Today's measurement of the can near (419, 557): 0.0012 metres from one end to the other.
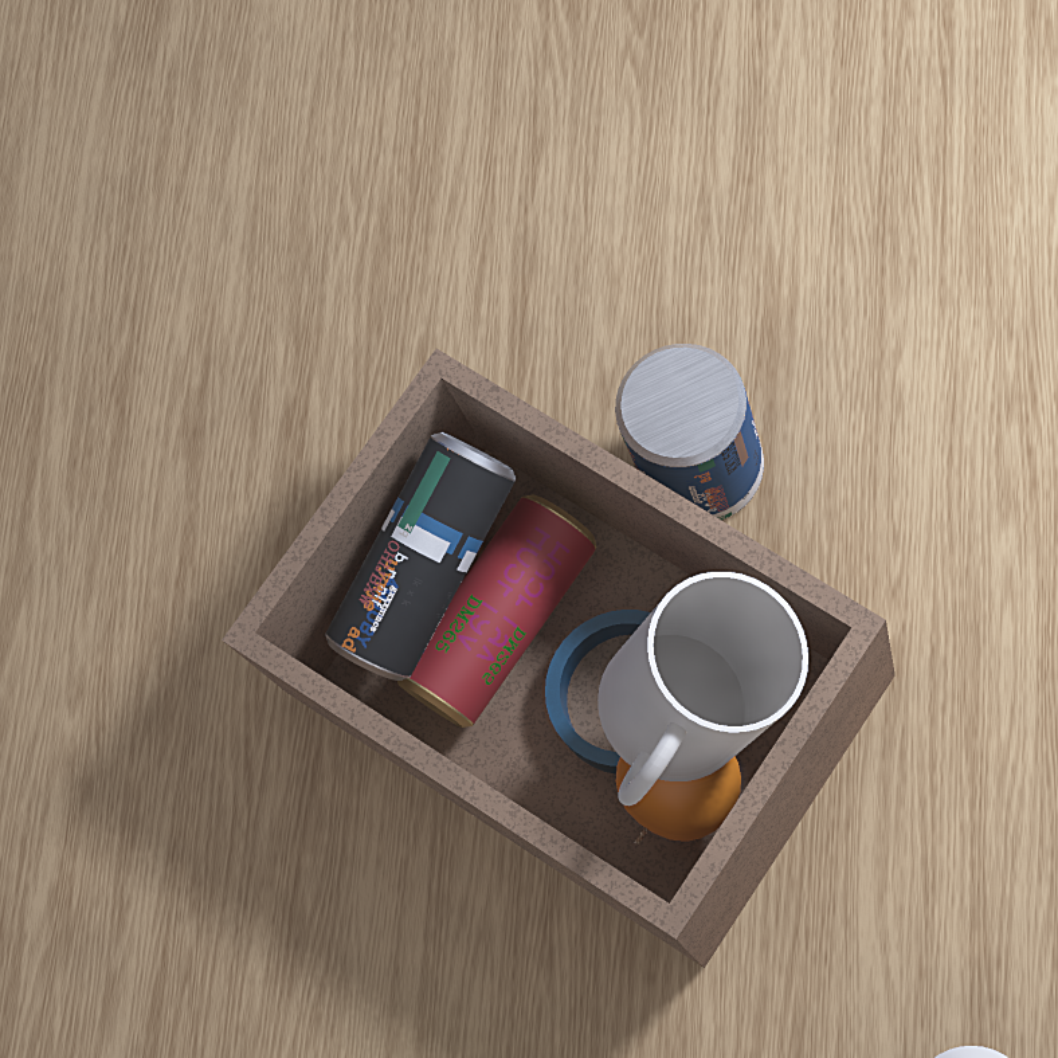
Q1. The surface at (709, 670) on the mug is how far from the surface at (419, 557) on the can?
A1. around 0.17 metres

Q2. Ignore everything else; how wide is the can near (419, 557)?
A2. around 0.05 metres

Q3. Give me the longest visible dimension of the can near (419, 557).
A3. Roughly 0.14 metres. The 0.0012 metres figure must have the wrong number or unit.

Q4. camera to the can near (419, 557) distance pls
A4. around 1.24 metres

